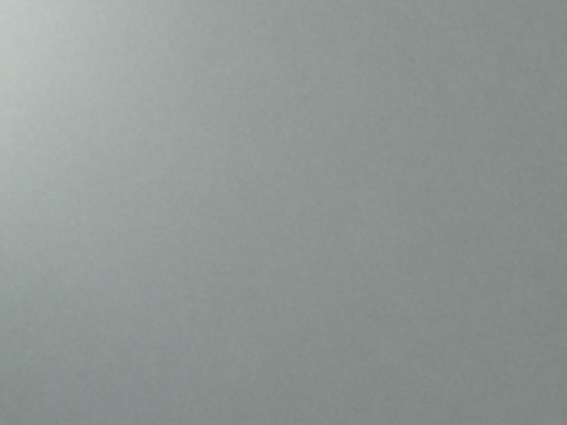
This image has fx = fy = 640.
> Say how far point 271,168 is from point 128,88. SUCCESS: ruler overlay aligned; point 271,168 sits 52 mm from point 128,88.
52 mm.
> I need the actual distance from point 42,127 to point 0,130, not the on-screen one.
11 mm.
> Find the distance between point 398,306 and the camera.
228 mm.
